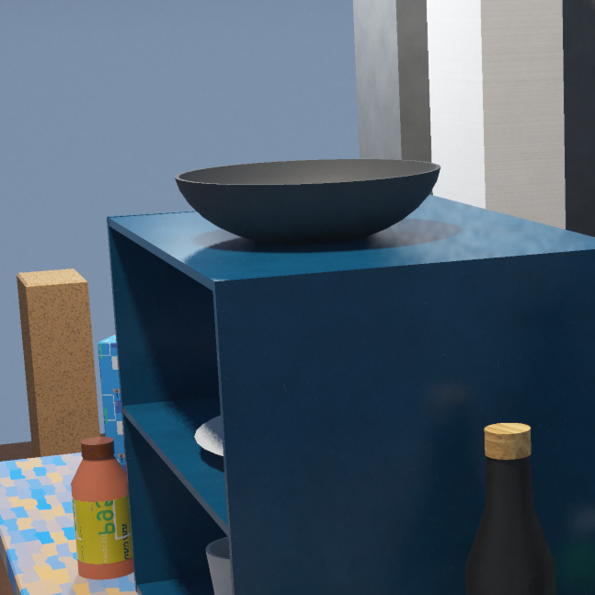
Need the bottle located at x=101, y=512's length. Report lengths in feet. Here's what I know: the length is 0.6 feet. 0.6 feet
